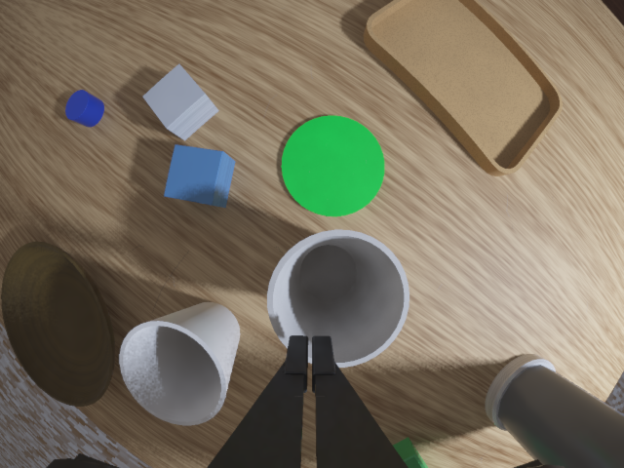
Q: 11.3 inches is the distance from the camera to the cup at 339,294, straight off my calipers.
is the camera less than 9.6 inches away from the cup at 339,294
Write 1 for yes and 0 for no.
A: 0
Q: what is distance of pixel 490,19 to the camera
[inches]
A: 10.5 inches
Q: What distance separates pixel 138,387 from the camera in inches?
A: 7.6 inches
